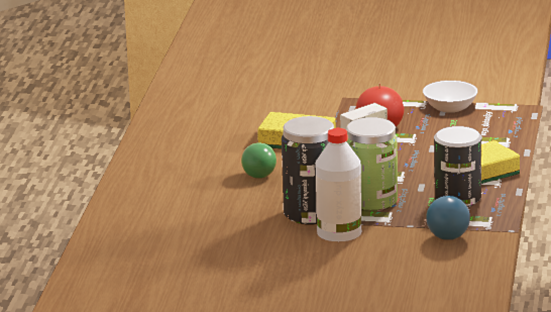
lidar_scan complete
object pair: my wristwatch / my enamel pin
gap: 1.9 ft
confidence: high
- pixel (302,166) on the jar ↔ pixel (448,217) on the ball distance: 0.8 ft
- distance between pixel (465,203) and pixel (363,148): 0.6 ft
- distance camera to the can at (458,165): 13 ft
